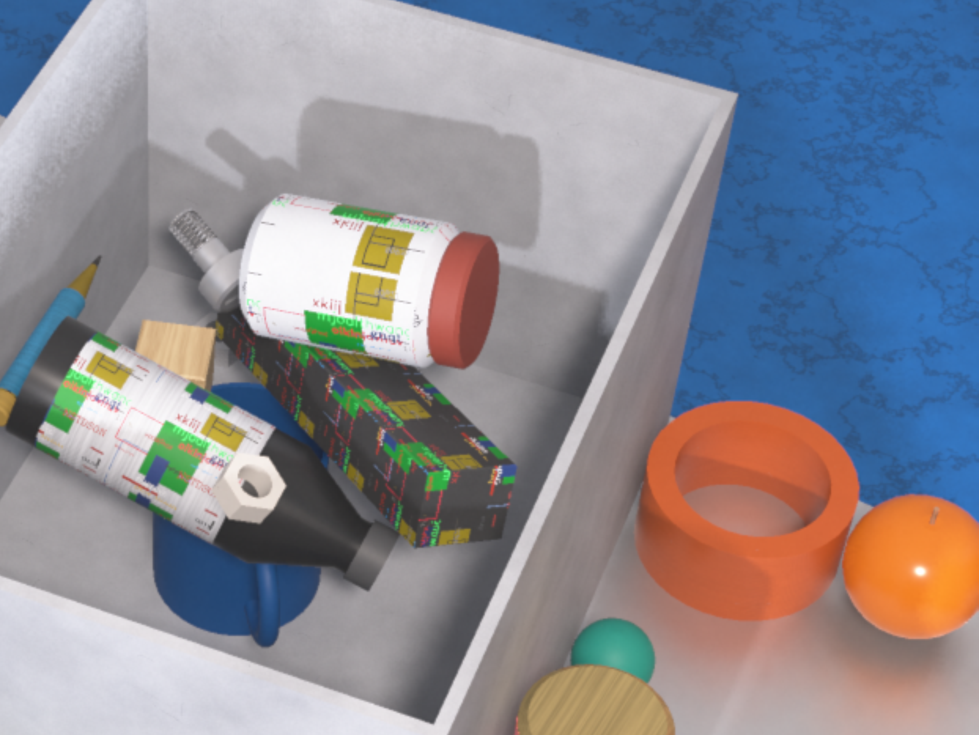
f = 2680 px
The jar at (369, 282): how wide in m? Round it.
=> 0.06 m
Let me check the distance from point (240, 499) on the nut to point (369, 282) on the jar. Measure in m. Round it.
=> 0.12 m
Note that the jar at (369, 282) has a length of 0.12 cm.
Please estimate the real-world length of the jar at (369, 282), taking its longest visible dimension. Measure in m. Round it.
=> 0.12 cm can't be right. It looks like about 0.12 m.
